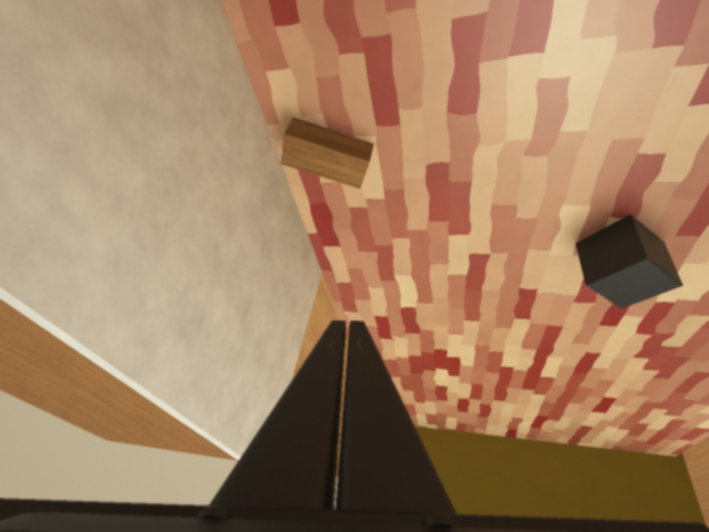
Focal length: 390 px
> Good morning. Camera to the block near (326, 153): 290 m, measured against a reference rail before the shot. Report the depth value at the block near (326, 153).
It looks closer to 293 mm, so I'd double-check that 290 m.
